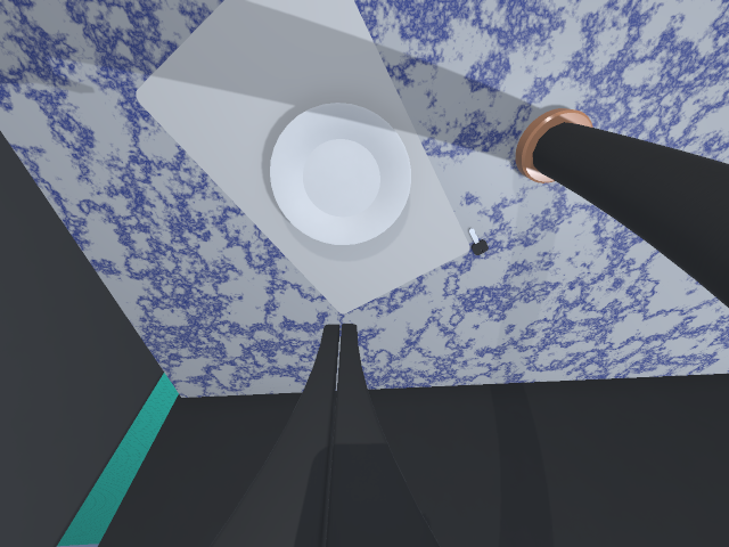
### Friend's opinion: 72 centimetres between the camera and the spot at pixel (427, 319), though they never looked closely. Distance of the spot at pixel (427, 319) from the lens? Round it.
57 centimetres.

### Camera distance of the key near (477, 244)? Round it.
47 centimetres.

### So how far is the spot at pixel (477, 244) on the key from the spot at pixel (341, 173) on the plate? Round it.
25 centimetres.

